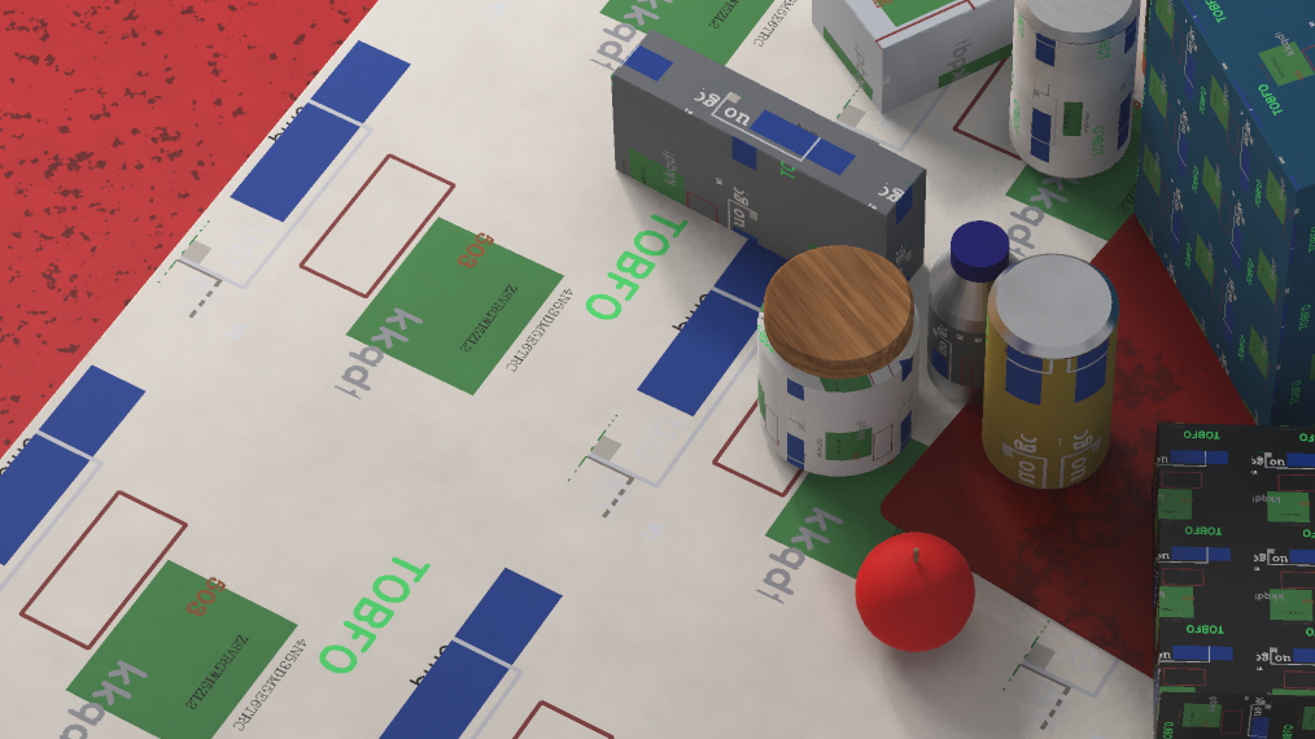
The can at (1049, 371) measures 0.06 meters across.
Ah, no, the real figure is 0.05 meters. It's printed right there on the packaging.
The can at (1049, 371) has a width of 0.05 meters.
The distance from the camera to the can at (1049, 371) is 2.03 meters.
